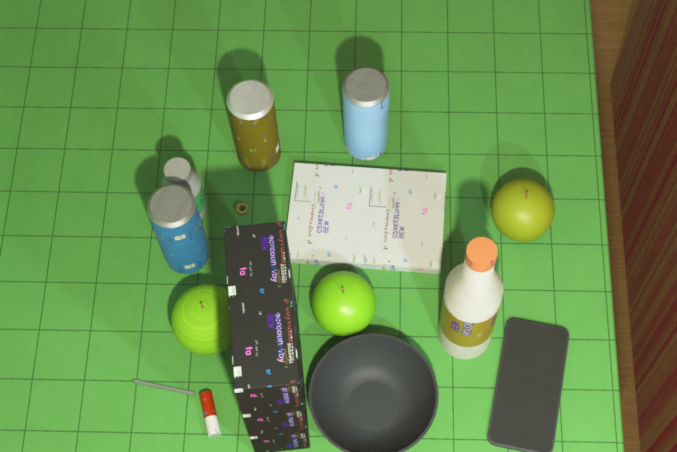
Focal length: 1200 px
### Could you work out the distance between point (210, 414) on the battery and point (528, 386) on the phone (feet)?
1.2 ft

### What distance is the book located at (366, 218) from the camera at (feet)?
4.6 ft

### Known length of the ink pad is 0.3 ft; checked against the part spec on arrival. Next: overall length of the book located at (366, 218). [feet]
0.6 ft

